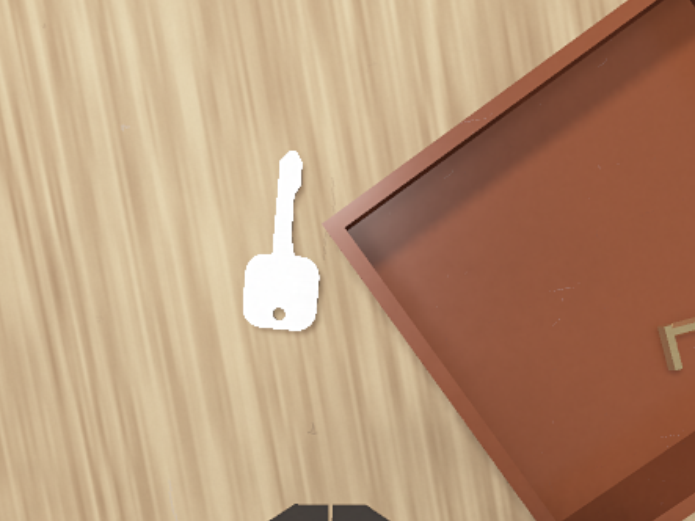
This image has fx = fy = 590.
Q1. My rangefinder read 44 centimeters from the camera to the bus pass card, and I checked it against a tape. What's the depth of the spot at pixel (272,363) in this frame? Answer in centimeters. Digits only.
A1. 17.6

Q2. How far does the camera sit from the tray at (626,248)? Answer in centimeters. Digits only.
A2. 17.3

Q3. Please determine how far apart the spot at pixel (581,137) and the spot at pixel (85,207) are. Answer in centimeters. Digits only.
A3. 14.7

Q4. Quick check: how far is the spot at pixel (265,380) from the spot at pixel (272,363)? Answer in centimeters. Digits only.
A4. 0.6

